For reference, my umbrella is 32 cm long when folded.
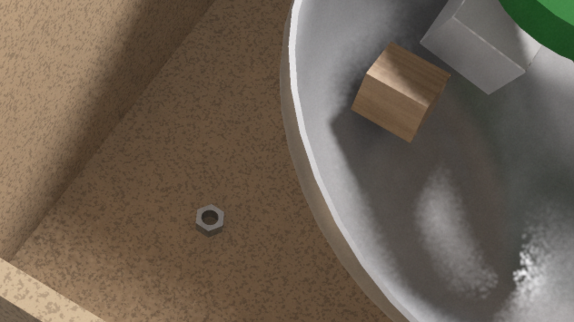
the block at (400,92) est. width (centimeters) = 2.9
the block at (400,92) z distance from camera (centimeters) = 54.2
